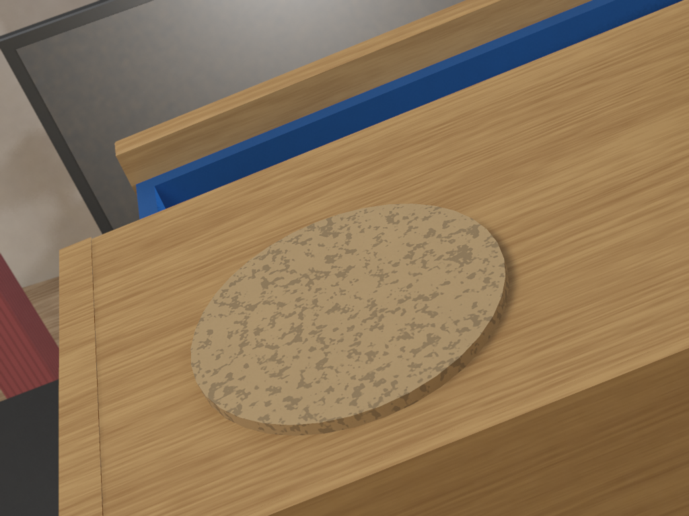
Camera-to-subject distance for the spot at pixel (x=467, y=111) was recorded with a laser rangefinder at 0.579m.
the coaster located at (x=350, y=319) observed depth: 0.471m
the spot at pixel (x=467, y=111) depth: 0.579m
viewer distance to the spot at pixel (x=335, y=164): 0.58m
